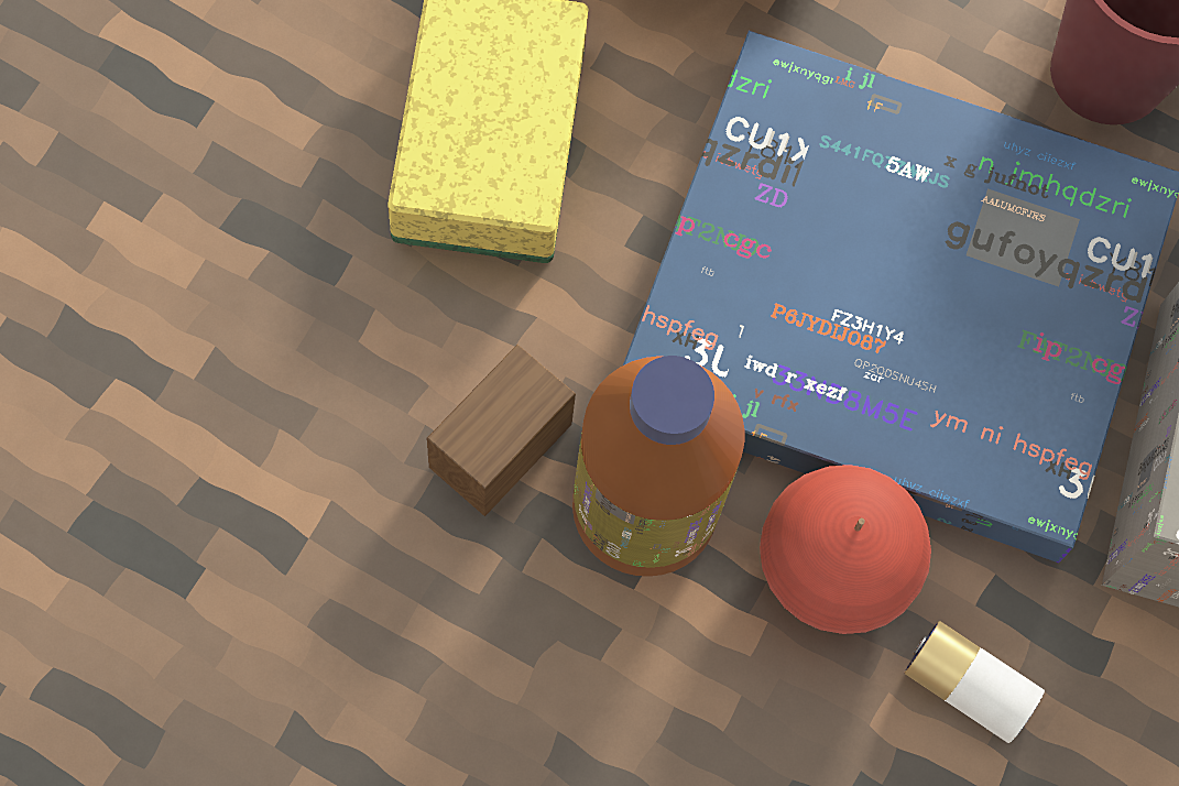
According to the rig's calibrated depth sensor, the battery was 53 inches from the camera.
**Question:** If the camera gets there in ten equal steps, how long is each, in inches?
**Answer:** 5.3

